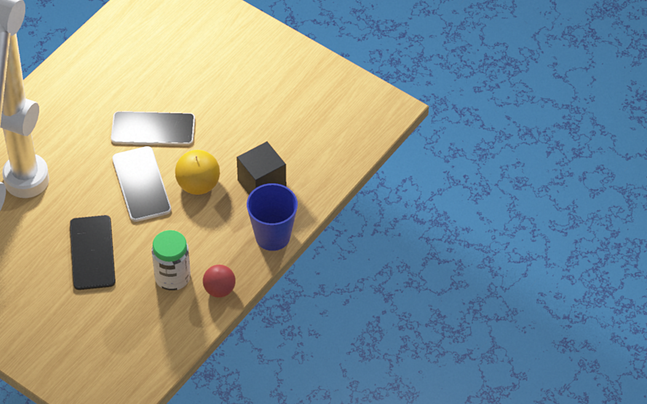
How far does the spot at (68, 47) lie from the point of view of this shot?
Its depth is about 3.63 m.

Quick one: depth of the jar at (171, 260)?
Roughly 3.23 m.

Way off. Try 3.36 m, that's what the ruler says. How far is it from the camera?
It's 3.36 m away.

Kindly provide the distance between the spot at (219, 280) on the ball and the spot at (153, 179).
It comes to 0.29 m.

